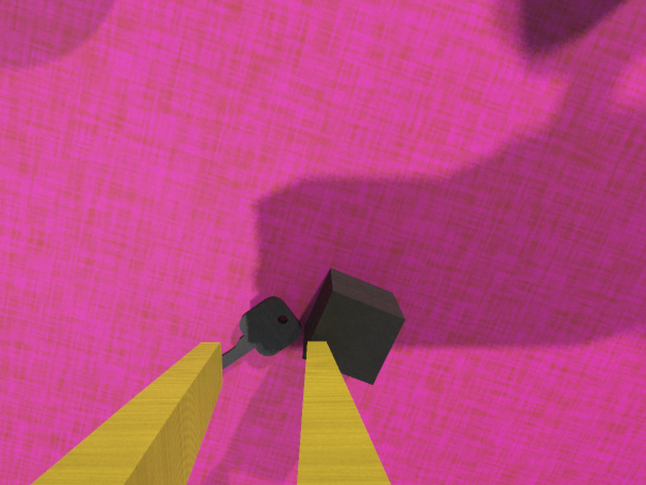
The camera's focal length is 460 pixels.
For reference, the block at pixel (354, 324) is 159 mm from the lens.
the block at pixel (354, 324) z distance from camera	159 mm
